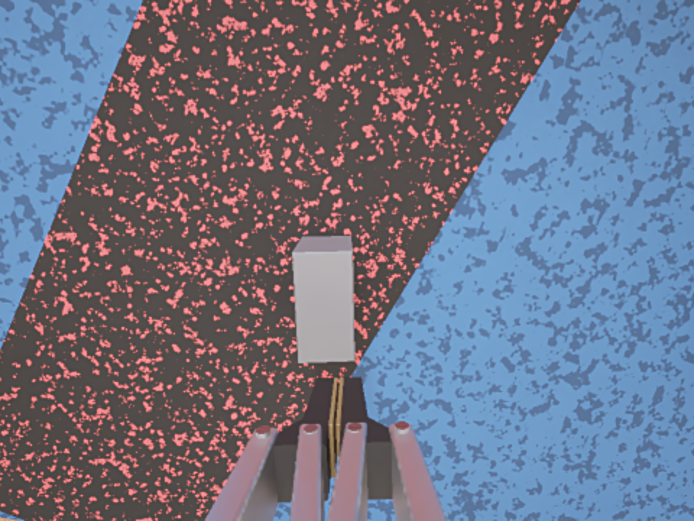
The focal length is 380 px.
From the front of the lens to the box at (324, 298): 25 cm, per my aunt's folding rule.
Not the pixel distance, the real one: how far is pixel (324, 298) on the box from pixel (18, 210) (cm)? 25.2 cm
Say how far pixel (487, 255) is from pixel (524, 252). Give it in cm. 3.1 cm
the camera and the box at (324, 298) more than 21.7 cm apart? Yep
